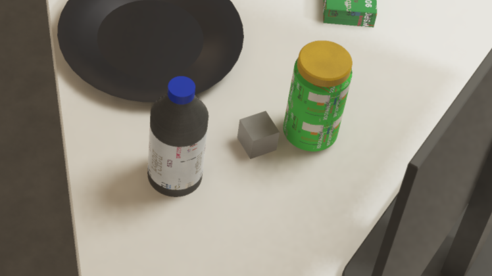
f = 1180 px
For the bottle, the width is 0.2 feet.
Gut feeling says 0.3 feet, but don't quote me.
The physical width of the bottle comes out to 0.2 feet.
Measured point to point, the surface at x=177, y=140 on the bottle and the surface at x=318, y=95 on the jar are 0.6 feet apart.
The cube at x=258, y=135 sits 4.7 feet from the camera.
